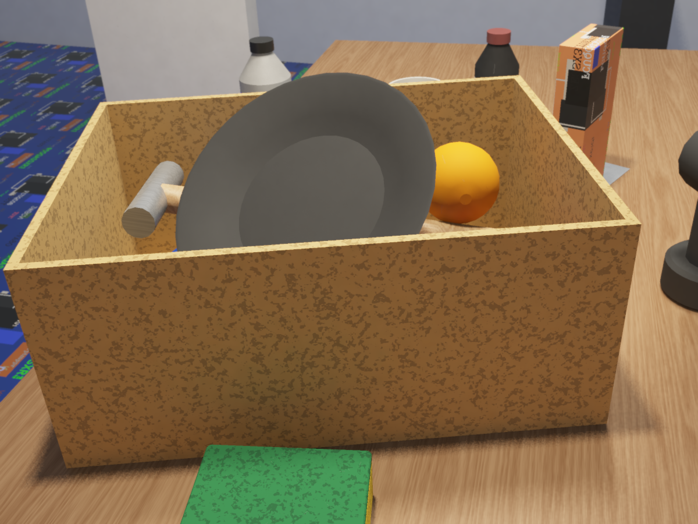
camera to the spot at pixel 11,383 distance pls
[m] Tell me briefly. Looks like 1.616m.
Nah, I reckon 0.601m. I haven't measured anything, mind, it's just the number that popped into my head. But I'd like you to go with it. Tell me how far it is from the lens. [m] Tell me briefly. Approximately 1.616m.
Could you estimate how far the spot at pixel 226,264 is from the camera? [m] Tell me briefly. It's about 0.491m away.
